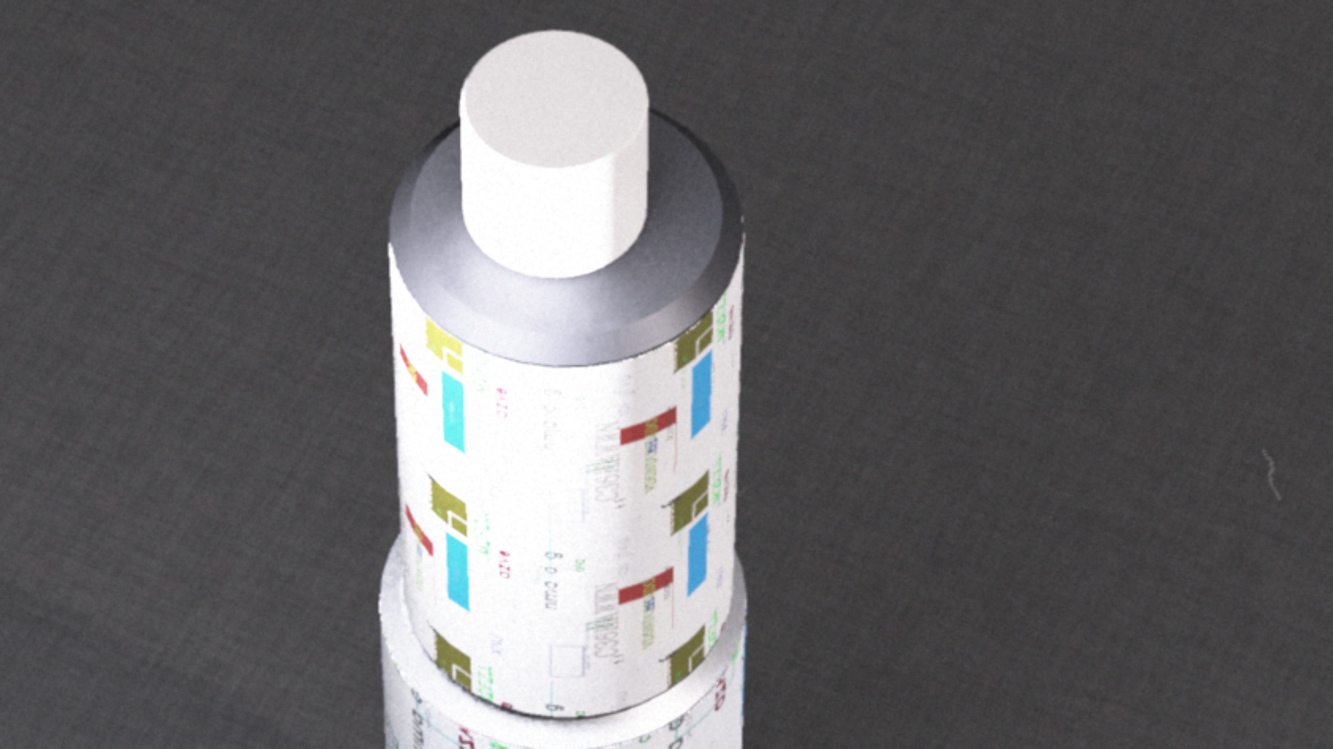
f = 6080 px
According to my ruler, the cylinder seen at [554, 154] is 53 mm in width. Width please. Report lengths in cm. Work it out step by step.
Actual size ~ 5.3 cm (your figure)
So the width is 5.3 cm.
